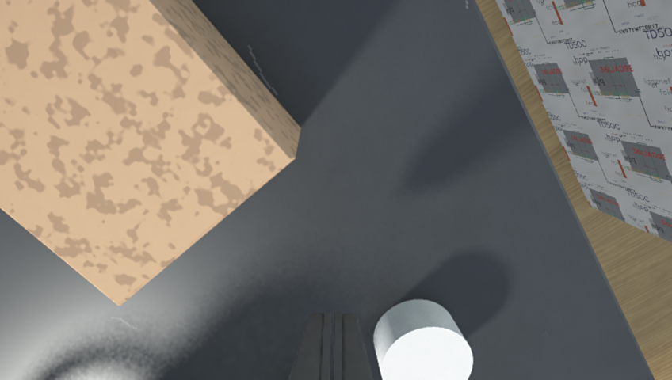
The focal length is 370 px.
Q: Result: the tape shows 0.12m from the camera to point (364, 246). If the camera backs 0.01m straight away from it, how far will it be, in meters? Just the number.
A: 0.13
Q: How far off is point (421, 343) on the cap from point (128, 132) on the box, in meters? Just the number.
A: 0.097
